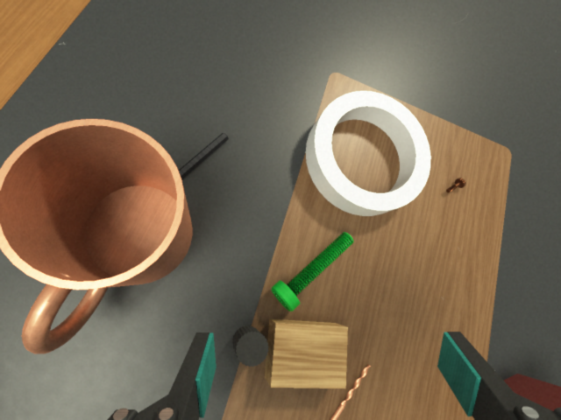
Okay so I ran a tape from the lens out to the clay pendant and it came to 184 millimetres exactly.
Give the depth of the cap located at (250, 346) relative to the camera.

207 millimetres

